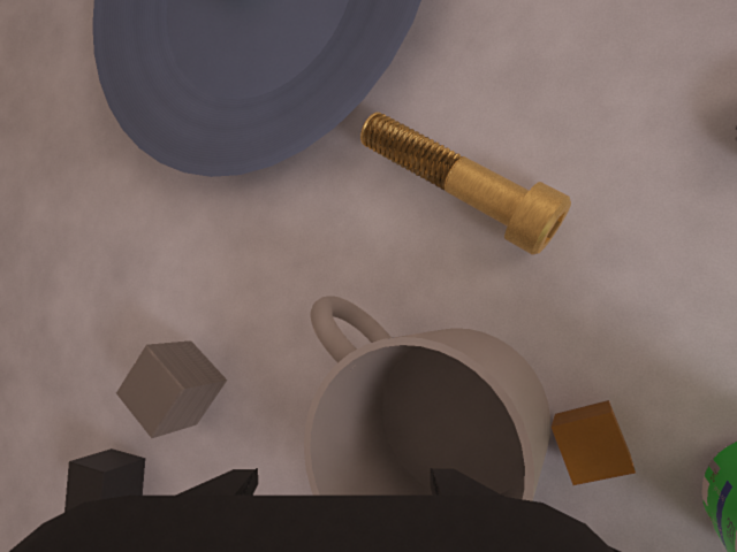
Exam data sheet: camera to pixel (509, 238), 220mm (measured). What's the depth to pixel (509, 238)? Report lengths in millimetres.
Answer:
220mm
